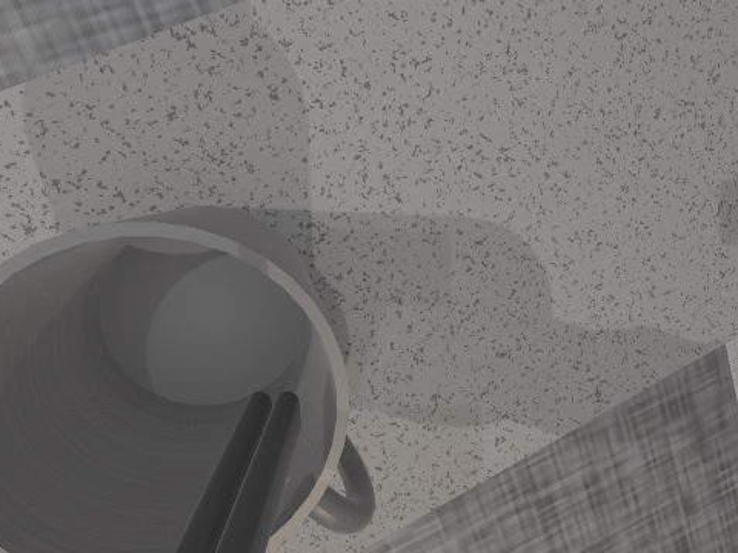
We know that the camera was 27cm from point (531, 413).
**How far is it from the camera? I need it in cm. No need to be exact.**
27cm

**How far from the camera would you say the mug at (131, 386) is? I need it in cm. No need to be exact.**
Approx. 22cm

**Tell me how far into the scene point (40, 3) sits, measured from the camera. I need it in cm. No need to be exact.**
Approx. 21cm

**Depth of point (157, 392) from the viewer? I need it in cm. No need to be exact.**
Approx. 23cm

